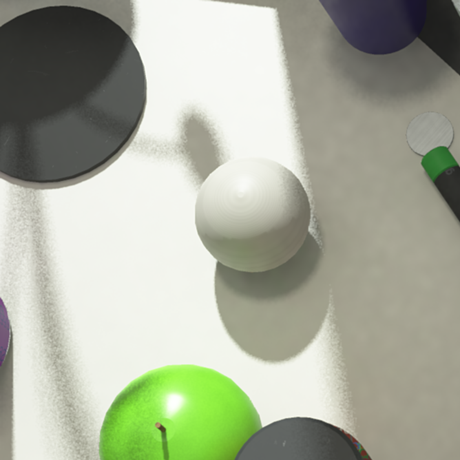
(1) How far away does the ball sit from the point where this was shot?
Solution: About 32.5 inches.
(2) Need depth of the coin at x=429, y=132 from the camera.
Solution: About 34.9 inches.
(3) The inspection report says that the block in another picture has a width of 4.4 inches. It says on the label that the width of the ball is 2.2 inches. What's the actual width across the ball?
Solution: 2.2 inches.
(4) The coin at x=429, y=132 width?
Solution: About 1 inch.
